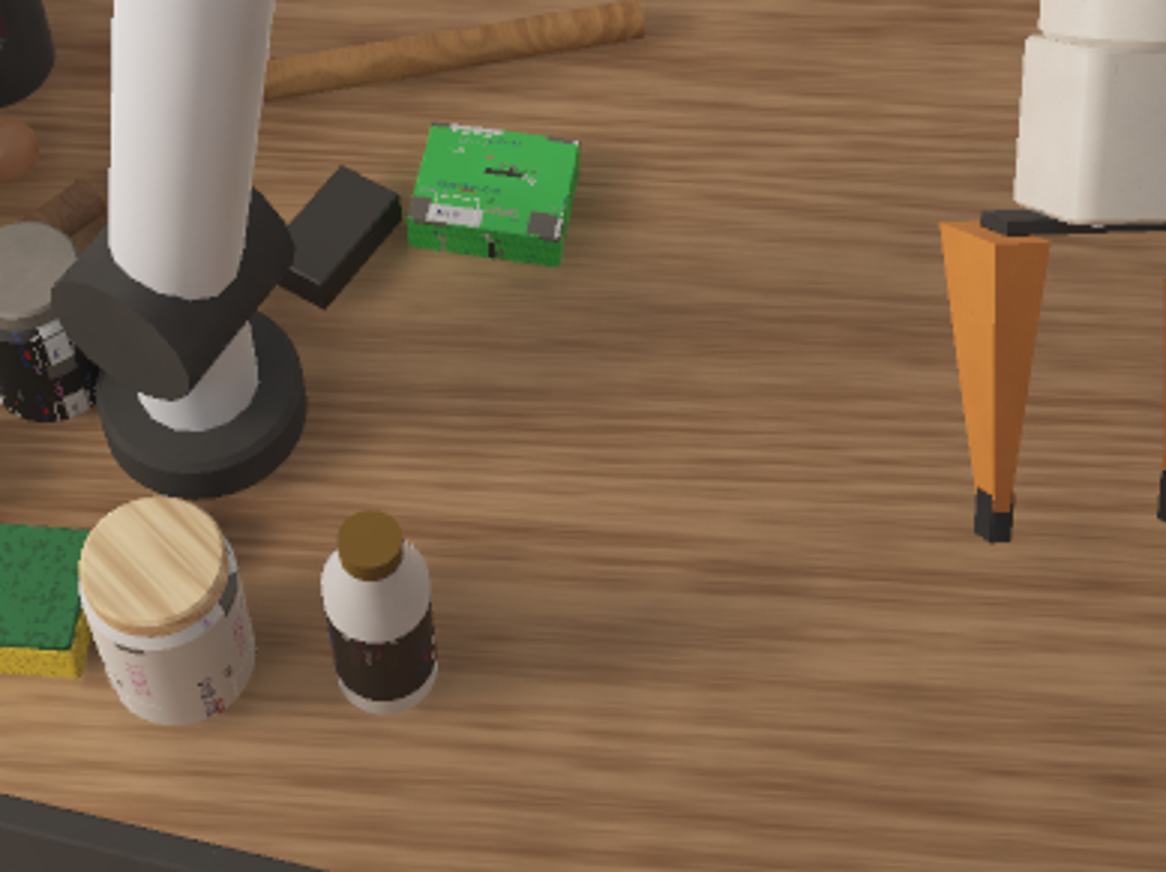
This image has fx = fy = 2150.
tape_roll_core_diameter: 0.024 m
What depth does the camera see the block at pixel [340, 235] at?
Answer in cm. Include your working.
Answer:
Actual span ≈ 4.6 cm
Edge pixels: (304, 210), (363, 260)
Span in the image = √((363 - 304)² + (260 - 210)²) = 77 px
Distance = focal length × actual span / span in the image = 2150 × 4.6 / 77 = 128.4 cm
